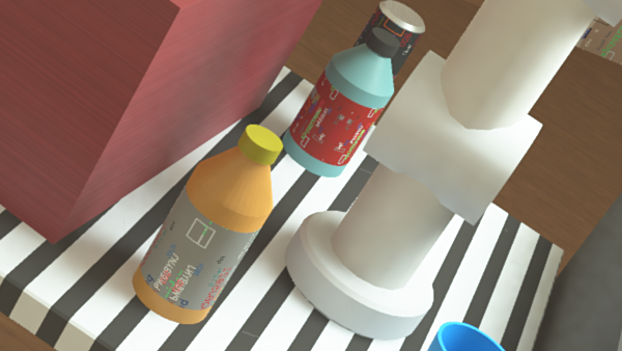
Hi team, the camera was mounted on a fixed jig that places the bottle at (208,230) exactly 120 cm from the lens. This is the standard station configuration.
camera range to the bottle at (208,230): 120 cm
